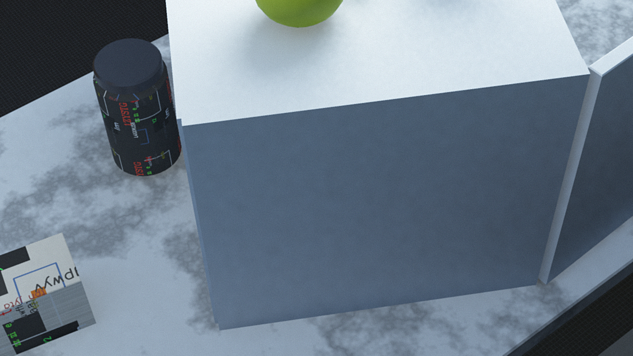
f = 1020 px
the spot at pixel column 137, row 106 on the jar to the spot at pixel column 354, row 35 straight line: 0.293 metres.
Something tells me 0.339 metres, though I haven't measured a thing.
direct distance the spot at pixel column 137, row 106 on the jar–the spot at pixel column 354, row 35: 0.293 metres.
